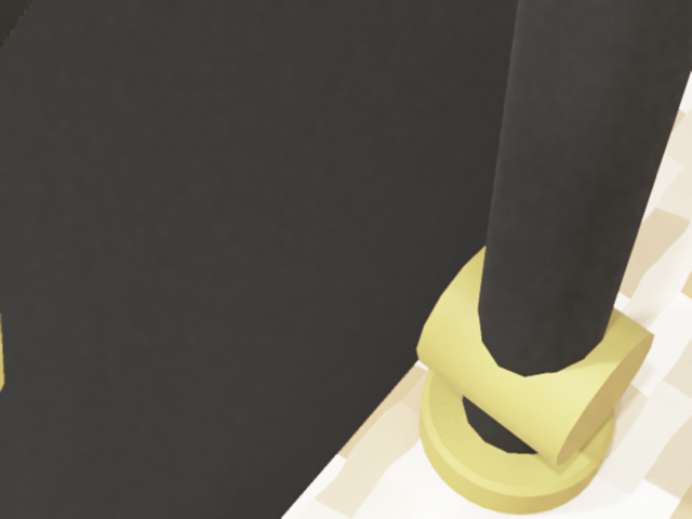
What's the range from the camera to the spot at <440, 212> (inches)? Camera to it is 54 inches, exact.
54 inches
